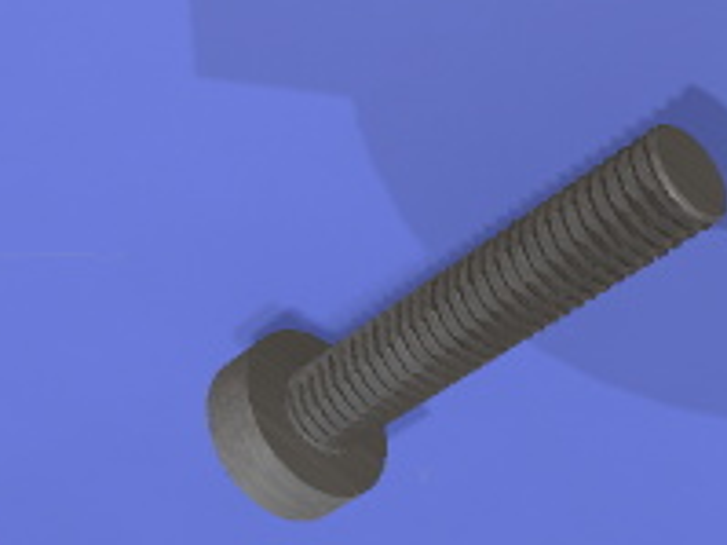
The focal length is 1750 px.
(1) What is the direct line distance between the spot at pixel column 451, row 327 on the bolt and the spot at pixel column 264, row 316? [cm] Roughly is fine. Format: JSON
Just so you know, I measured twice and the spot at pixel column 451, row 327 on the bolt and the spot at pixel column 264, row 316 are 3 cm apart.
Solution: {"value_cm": 3}
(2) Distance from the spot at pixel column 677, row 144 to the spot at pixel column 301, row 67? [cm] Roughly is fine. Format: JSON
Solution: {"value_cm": 4}
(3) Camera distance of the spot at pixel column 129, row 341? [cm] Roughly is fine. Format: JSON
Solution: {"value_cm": 20}
